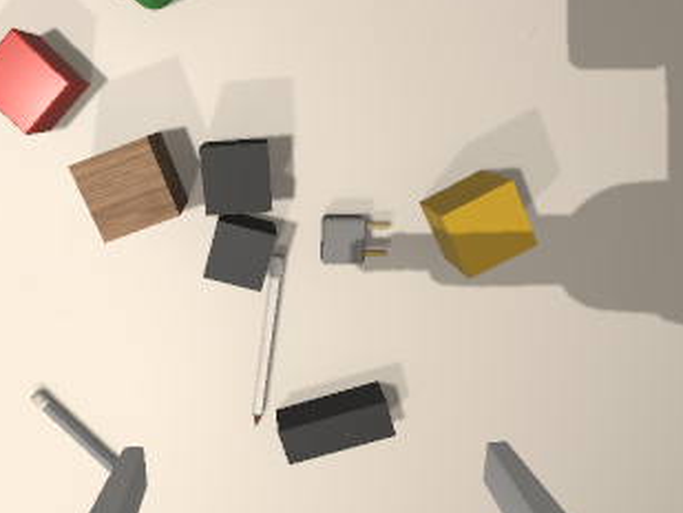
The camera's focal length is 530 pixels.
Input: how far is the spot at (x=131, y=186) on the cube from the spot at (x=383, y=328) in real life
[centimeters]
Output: I'd say 20.1 centimetres.
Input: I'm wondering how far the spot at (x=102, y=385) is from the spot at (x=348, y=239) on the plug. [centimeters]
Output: Somewhere around 20.8 centimetres.
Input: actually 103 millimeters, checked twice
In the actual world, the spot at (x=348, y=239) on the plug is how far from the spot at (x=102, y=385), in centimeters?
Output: You said it's 10.3 centimetres.
